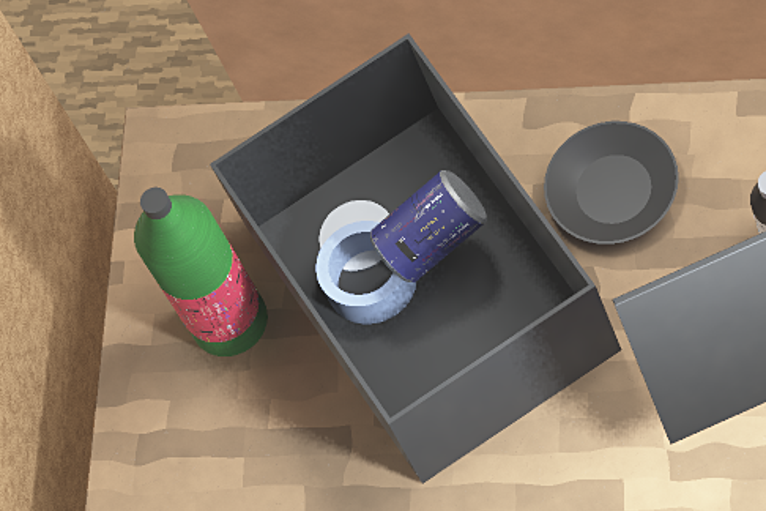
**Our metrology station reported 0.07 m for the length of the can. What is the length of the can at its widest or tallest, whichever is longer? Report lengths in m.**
0.07 m

